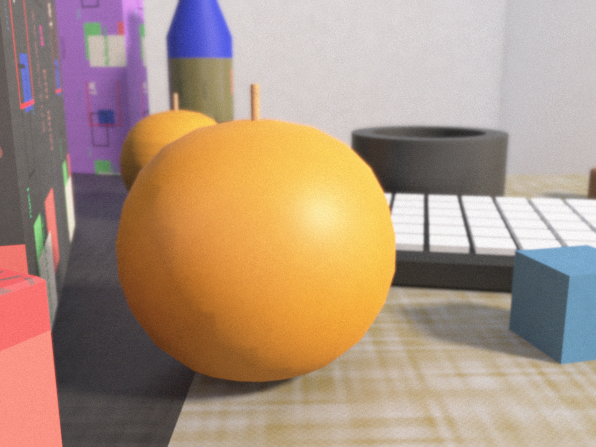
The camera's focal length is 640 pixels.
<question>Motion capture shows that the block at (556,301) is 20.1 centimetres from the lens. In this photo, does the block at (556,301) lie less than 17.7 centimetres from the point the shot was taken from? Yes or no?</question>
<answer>No.</answer>
